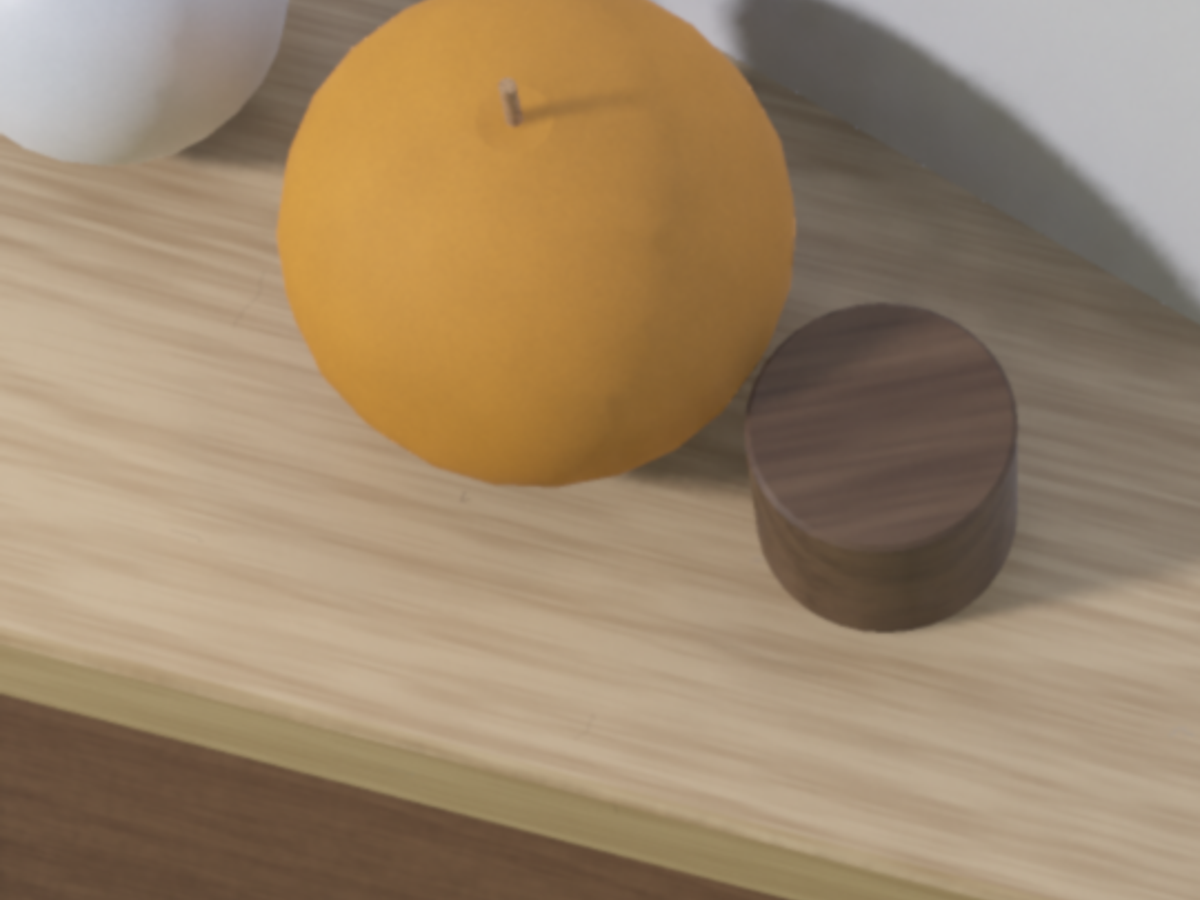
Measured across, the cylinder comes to 4 cm.
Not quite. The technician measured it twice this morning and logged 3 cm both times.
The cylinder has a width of 3 cm.
